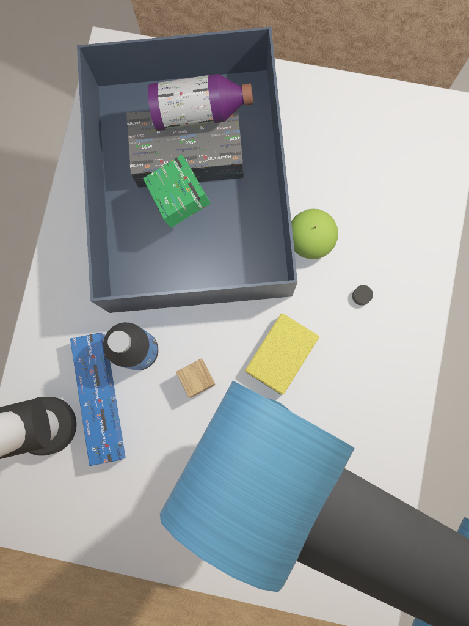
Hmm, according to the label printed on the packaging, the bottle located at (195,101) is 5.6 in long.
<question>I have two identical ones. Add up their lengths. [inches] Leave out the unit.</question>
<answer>11.2</answer>
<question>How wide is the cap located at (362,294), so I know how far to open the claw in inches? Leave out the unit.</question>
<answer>1.2</answer>
